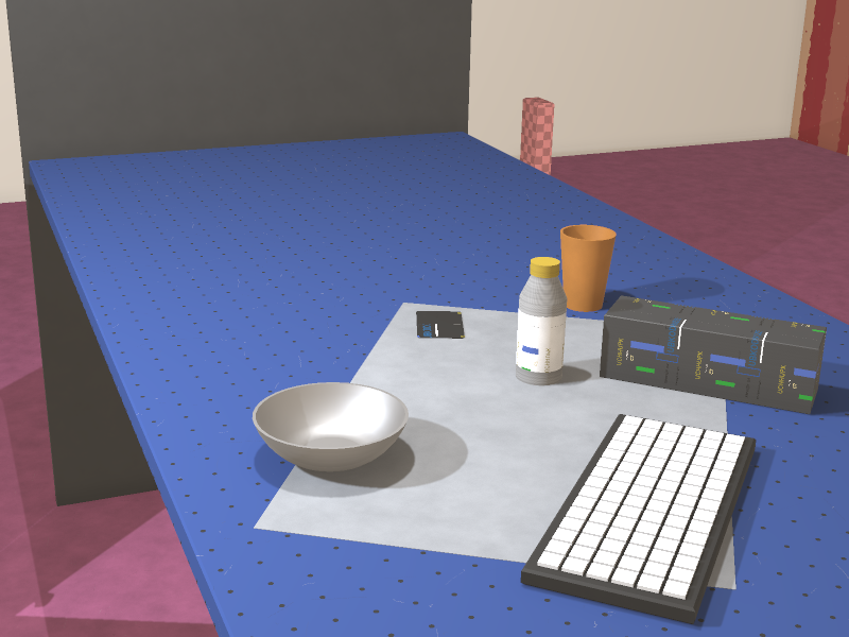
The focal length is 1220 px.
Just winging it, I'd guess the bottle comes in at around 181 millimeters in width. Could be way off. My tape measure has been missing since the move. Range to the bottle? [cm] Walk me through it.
True span ≈ 4.8 cm
Edge pixels: (518, 319), (564, 322)
Apparent span = √((564 - 518)² + (322 - 319)²) = 46 px
Distance = focal length · true span / apparent span = 1220 · 4.8 / 46 = 127.3 cm
